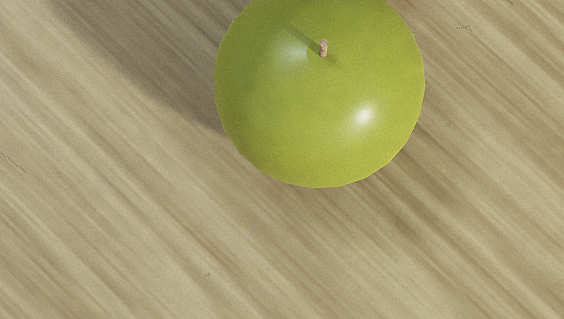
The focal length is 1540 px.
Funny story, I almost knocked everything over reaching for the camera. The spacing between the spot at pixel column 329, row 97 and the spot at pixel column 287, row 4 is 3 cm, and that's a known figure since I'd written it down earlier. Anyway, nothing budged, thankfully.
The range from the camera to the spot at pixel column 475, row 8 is 49 cm.
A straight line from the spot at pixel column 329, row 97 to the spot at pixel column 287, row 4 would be 3 cm long.
